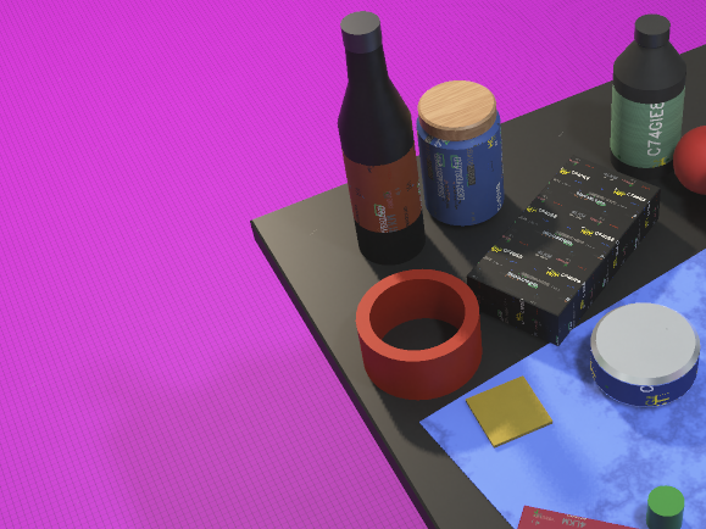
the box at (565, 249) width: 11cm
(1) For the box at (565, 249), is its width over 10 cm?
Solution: Yep
